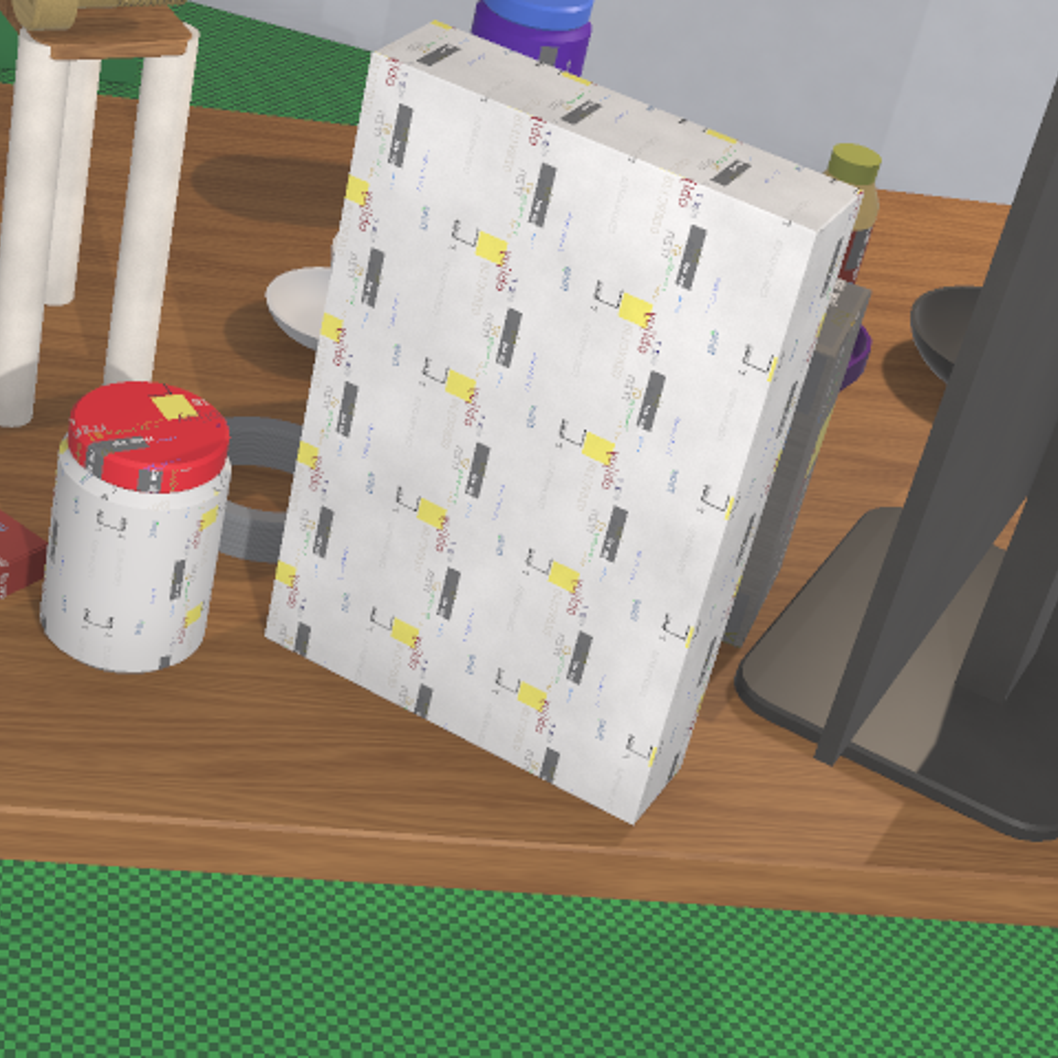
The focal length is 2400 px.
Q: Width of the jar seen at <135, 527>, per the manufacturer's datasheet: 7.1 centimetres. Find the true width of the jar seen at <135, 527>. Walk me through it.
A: Real span ≈ 7.1 cm (from the question)
No estimate is needed, so the answer is 7.1 cm.
